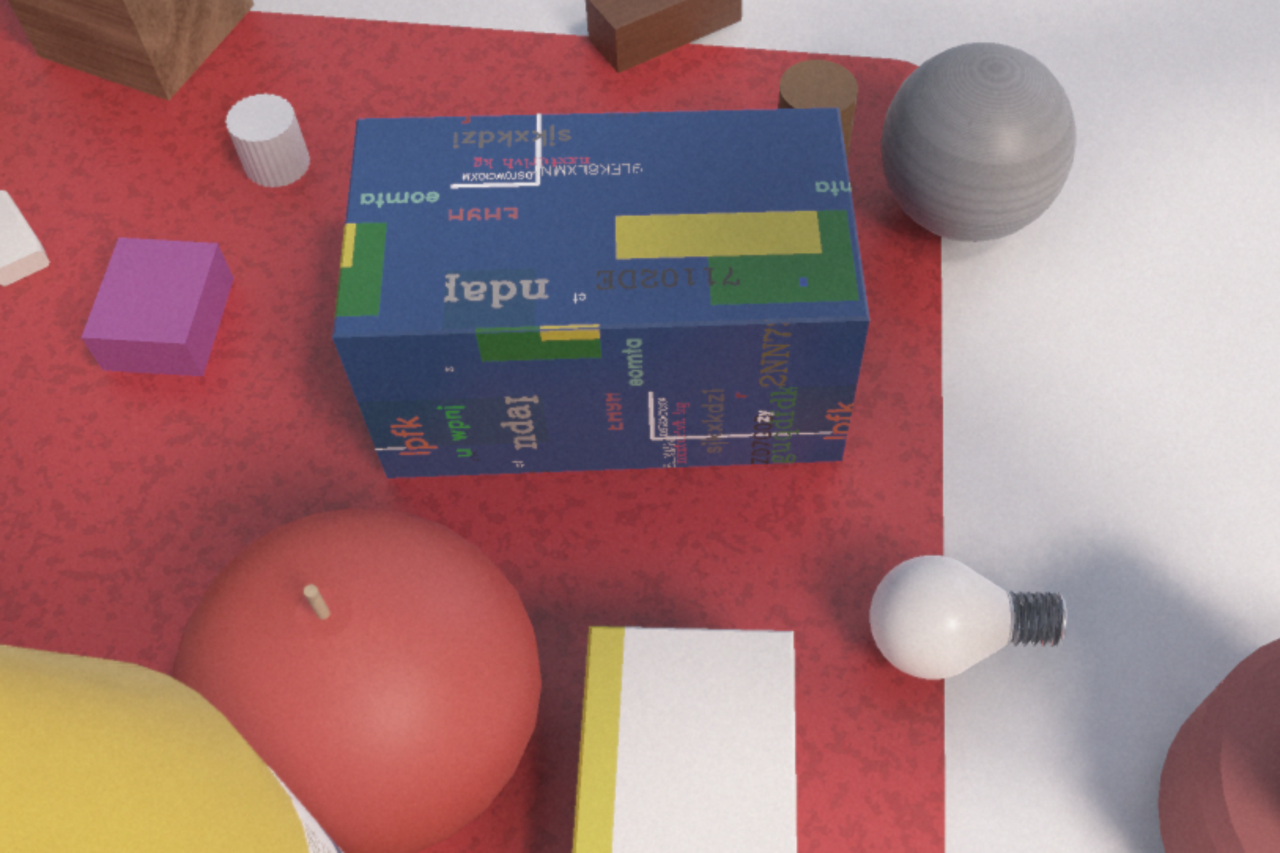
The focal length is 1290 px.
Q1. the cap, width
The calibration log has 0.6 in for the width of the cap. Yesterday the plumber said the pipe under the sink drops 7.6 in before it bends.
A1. 0.6 in

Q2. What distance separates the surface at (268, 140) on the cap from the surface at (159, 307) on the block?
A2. approximately 2 in

